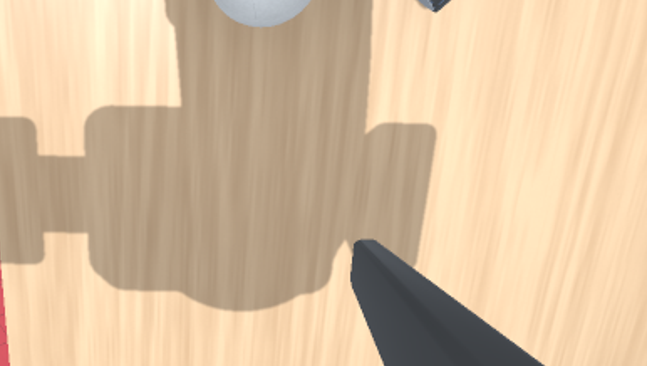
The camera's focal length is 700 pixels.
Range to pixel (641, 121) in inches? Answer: Roughly 8.2in
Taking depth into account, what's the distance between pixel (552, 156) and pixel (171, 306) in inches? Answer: Roughly 4.5in
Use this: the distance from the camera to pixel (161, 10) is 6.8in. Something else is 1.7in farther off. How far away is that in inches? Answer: 8.5in
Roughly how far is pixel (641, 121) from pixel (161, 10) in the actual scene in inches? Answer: Roughly 5.1in
